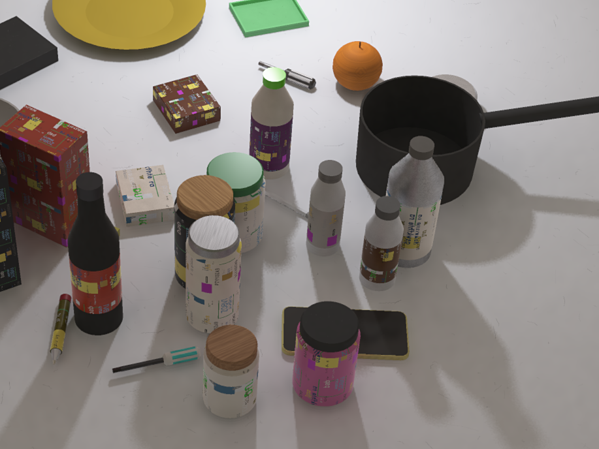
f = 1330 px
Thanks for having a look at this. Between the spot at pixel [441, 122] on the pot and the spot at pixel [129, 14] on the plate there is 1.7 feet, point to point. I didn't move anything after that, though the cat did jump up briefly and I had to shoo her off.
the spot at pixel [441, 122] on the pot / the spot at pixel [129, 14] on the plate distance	1.7 feet
